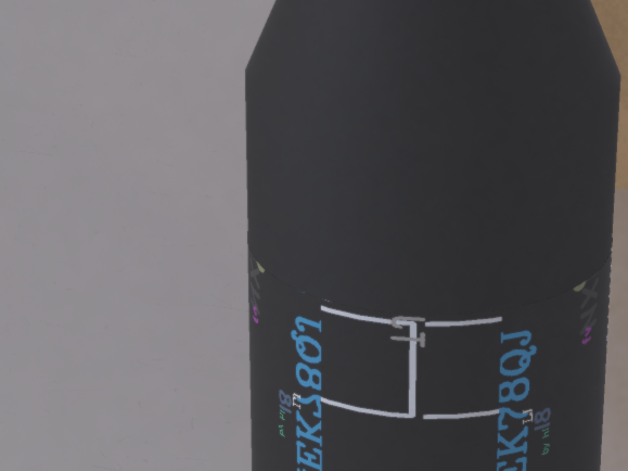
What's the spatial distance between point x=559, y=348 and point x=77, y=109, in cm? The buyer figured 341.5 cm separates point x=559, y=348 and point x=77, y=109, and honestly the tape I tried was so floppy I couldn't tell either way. 281.6 cm.
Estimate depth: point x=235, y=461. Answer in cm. 239.3 cm.
